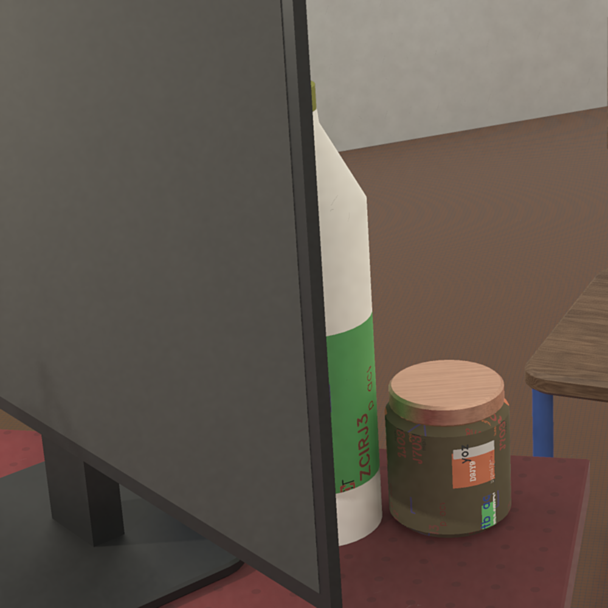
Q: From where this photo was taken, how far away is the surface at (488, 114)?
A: 4963 mm.
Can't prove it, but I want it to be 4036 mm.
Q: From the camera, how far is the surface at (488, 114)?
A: 4963 mm.
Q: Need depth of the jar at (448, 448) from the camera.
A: 1176 mm.
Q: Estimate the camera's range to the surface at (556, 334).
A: 2478 mm.
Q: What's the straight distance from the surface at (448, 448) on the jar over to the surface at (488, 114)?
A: 3861 mm.
